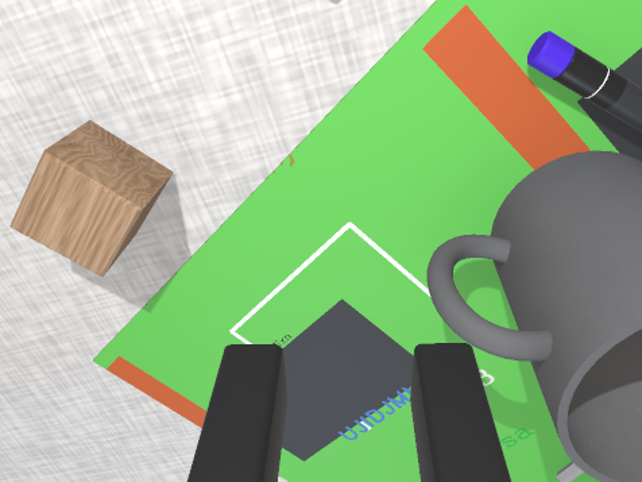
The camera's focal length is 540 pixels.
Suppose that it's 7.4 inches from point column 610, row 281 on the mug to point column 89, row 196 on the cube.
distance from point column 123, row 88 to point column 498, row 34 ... 6.1 inches.
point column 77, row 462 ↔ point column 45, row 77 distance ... 9.9 inches.
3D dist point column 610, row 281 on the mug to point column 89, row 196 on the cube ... 7.4 inches.
